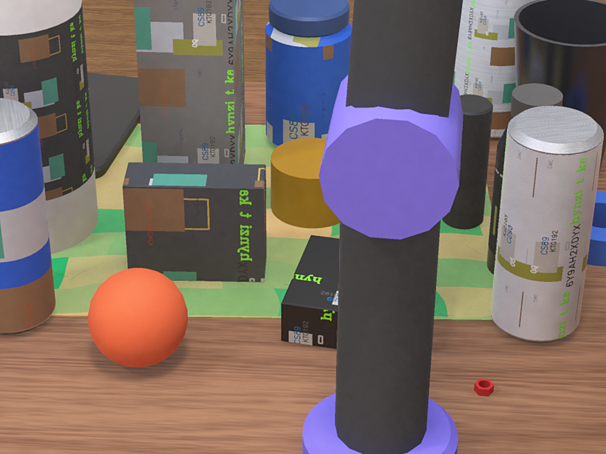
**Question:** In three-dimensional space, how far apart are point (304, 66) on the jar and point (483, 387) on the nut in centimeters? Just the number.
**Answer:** 29

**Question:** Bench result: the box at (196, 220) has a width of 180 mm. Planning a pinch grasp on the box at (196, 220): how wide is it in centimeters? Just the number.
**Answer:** 18

